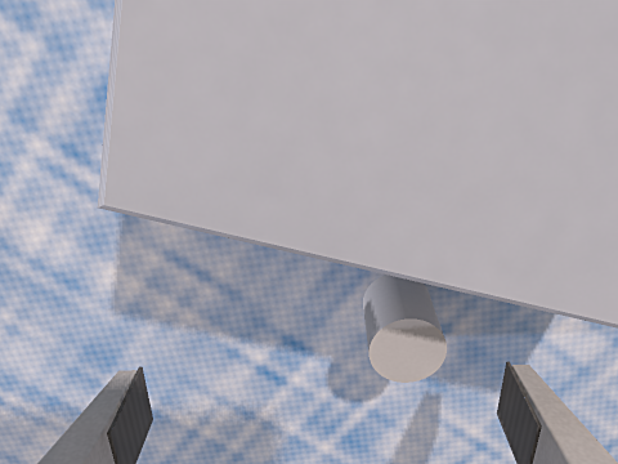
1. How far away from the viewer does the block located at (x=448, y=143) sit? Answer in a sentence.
The depth of the block located at (x=448, y=143) is 6.5 centimeters.
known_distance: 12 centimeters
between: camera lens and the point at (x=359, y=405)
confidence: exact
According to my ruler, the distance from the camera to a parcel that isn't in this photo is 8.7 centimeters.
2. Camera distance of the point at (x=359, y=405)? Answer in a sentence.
The z-distance from the camera to the point at (x=359, y=405) is 12 centimeters.
